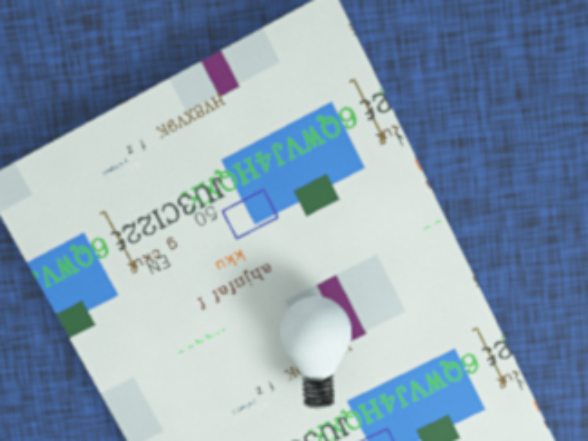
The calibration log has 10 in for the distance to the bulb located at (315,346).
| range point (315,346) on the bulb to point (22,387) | 4.6 in |
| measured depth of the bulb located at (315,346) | 10 in |
